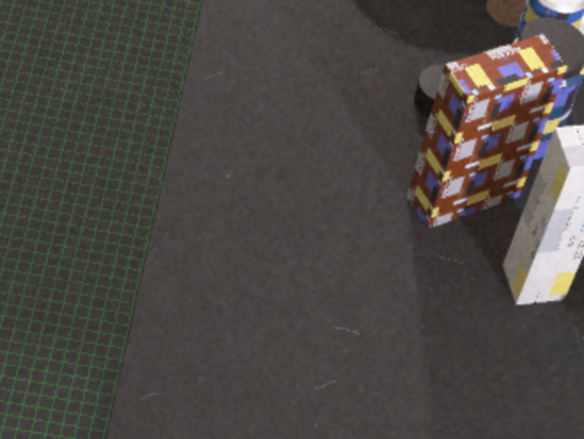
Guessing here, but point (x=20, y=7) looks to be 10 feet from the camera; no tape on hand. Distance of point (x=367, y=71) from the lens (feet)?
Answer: 5.5 feet
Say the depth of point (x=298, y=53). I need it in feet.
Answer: 5.5 feet
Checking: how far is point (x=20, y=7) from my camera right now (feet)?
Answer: 8.7 feet
